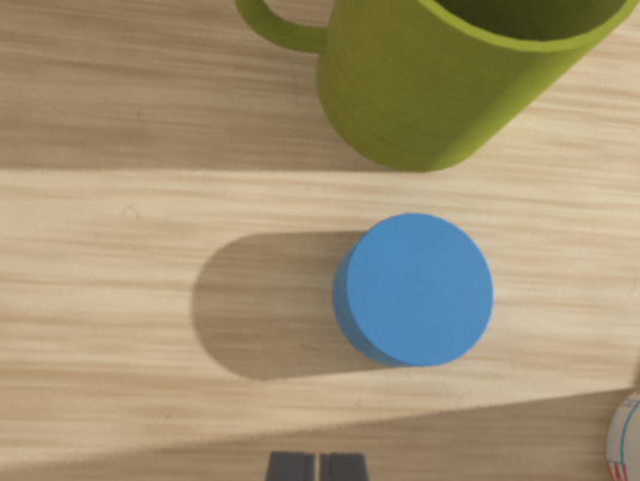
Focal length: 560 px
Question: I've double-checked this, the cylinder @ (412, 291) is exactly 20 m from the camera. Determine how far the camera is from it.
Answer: That 20 m doesn't fit this picture. I'd estimate 19.5 cm.

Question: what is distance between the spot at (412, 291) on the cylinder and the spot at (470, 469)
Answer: Approx. 7.2 cm

